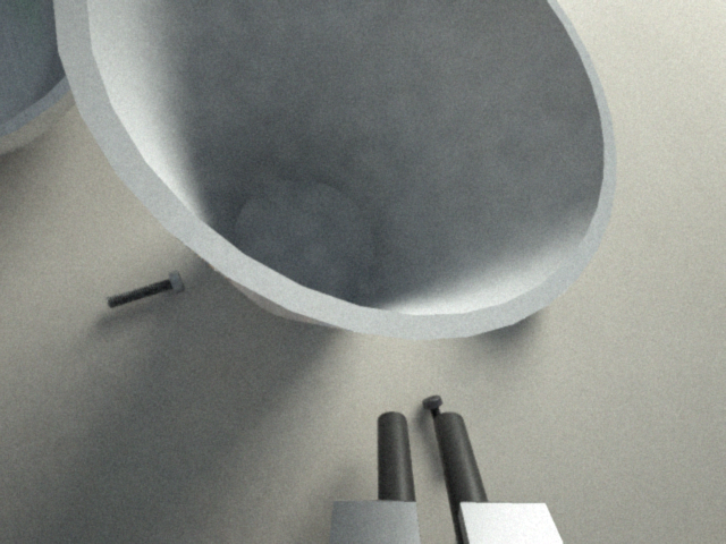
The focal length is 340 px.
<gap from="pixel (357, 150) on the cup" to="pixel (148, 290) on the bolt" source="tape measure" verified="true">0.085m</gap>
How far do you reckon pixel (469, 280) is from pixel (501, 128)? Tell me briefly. It comes to 0.042m.
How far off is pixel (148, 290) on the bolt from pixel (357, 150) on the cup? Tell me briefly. 0.085m, going by the figure you gave.
